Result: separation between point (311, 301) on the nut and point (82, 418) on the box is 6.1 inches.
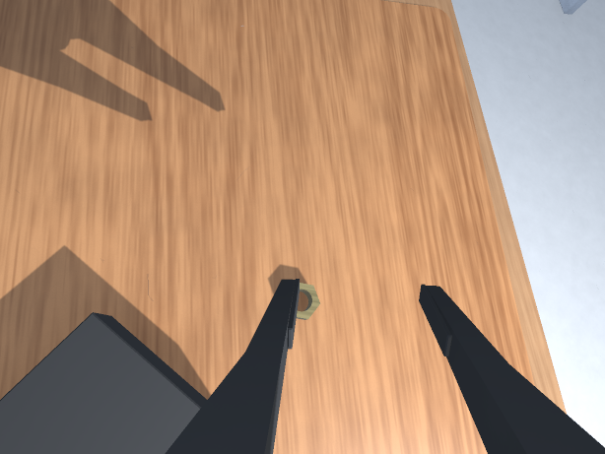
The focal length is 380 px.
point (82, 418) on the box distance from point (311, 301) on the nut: 6.1 inches
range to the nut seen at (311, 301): 11.3 inches
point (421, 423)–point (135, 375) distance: 8.3 inches
